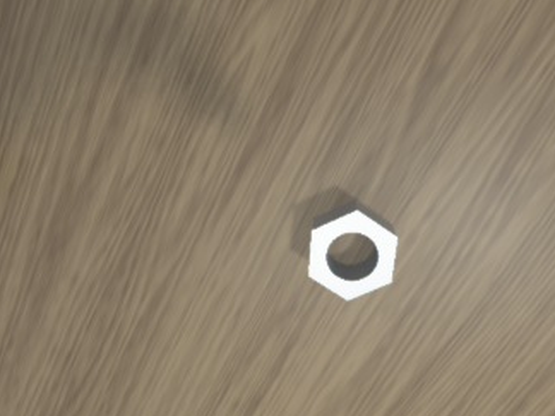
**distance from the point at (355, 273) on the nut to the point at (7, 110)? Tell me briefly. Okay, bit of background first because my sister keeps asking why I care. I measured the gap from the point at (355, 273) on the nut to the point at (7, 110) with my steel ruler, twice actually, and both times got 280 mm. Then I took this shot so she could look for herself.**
It comes to 280 mm.

